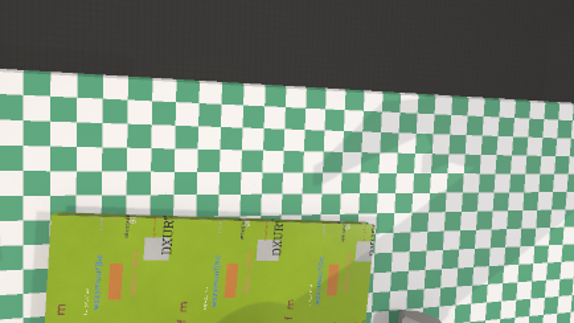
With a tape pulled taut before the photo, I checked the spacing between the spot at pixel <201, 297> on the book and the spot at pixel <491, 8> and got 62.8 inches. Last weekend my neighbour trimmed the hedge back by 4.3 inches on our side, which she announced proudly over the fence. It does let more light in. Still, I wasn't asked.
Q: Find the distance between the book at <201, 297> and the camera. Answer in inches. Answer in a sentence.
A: The camera is separated from the book at <201, 297> by 11.3 inches.
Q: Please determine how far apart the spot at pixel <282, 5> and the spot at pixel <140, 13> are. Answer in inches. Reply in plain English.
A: Straight-line distance, the spot at pixel <282, 5> to the spot at pixel <140, 13>: 16.6 inches.
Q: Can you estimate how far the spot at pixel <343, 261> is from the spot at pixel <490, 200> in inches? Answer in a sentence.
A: The direct distance between the spot at pixel <490, 200> and the spot at pixel <343, 261> works out to 5.8 inches.
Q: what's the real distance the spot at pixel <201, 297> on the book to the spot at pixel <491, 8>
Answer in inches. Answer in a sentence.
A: A straight line from the spot at pixel <201, 297> on the book to the spot at pixel <491, 8> would be 62.8 inches long.
